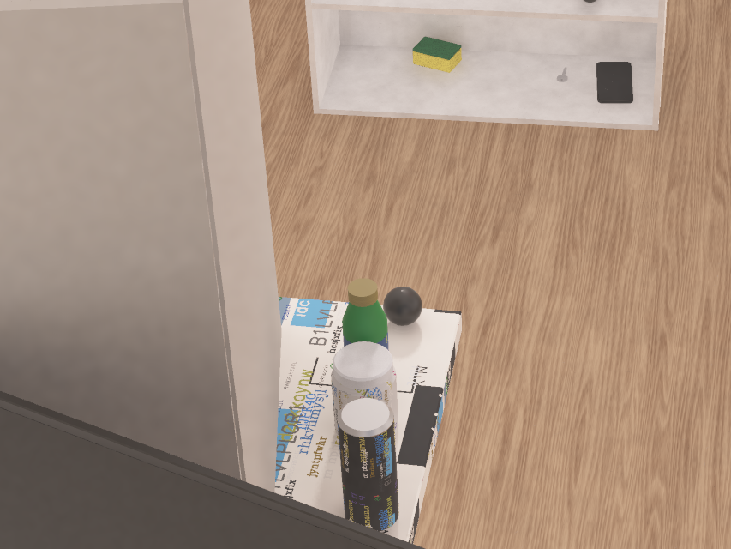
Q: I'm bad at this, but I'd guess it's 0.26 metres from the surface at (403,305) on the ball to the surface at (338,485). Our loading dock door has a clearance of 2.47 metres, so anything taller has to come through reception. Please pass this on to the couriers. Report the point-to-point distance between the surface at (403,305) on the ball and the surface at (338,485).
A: 0.25 metres.
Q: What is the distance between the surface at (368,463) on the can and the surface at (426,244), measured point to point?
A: 1.8 metres.
